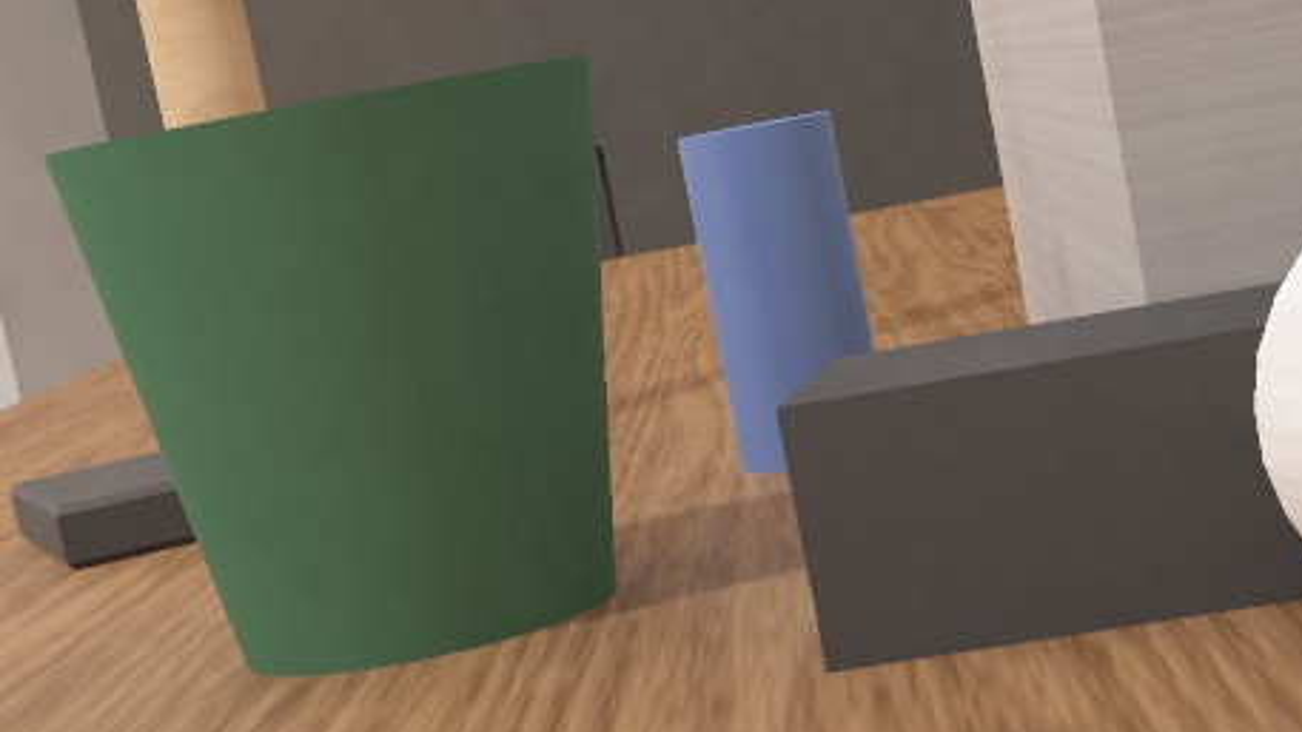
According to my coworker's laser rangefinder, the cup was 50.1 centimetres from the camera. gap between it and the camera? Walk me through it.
Distance from the camera ≈ 50.1 cm (given)
No estimate is needed, so the answer is 50.1 cm.
